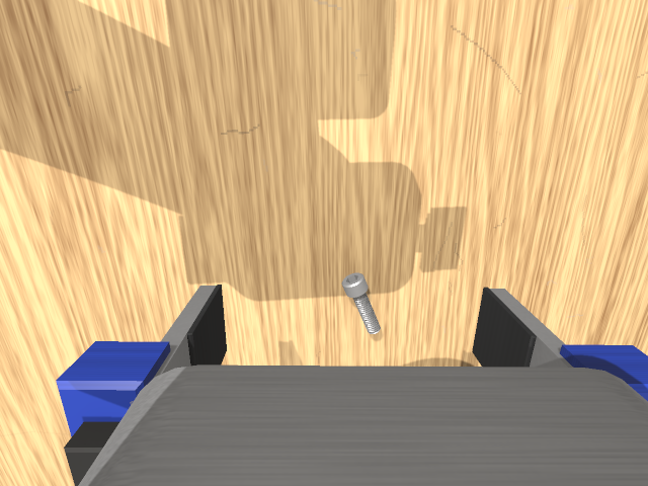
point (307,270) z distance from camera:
144 mm
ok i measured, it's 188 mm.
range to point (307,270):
188 mm
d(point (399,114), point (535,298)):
140 mm
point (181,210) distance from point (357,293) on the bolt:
94 mm
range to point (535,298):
217 mm
